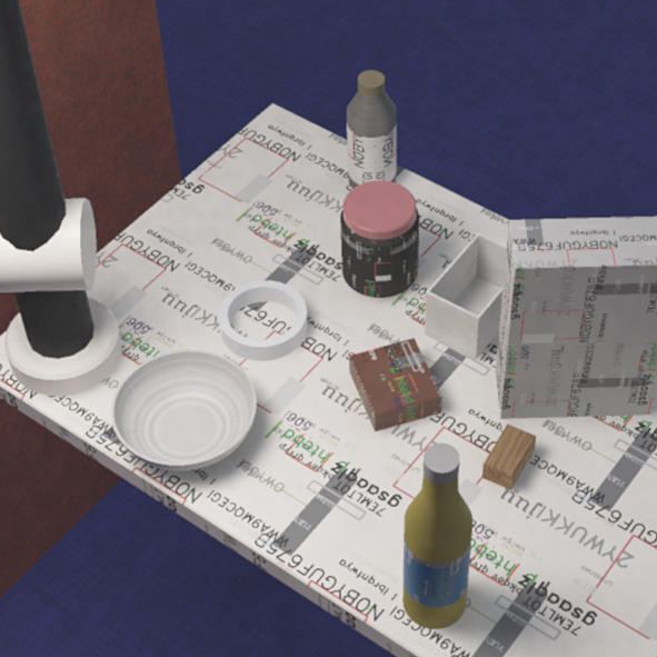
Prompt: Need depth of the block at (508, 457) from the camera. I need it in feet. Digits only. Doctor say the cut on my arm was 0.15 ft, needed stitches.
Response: 4.7

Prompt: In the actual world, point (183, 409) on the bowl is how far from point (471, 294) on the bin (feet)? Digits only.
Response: 1.1

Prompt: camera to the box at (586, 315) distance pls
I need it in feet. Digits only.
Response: 4.5

